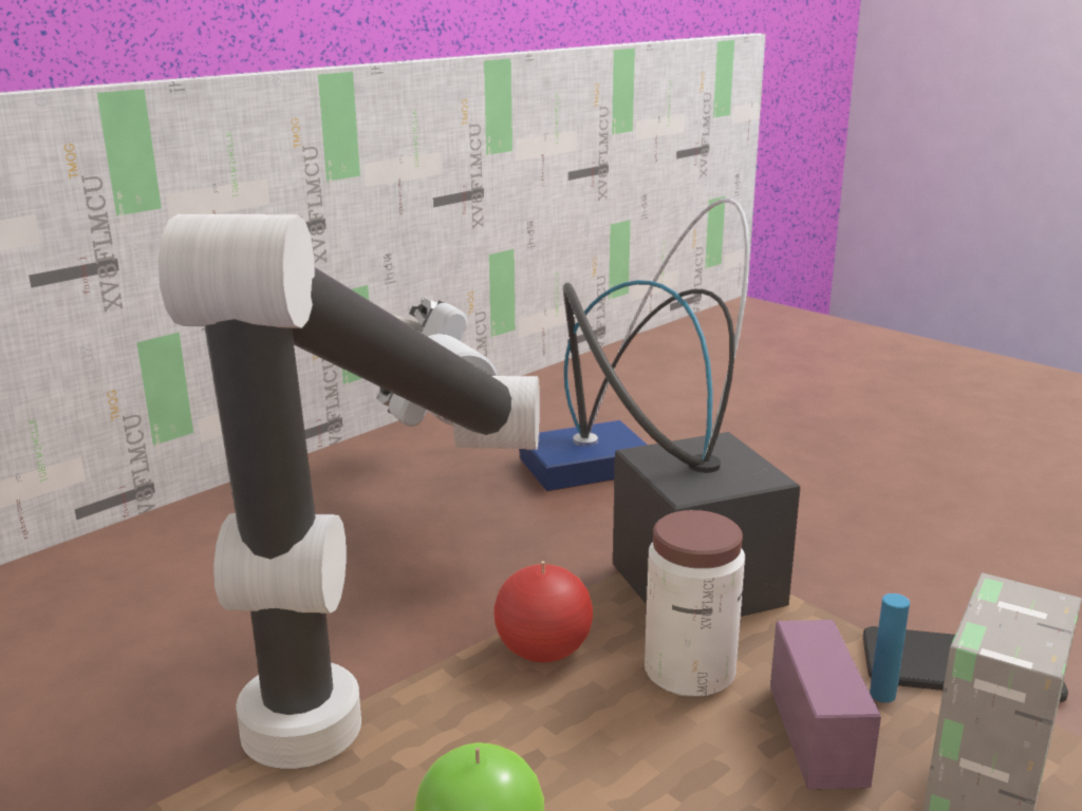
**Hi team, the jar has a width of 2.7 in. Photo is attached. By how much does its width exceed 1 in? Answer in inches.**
That comes to 1.7 in.

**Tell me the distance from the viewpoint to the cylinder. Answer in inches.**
30.9 in from the camera.

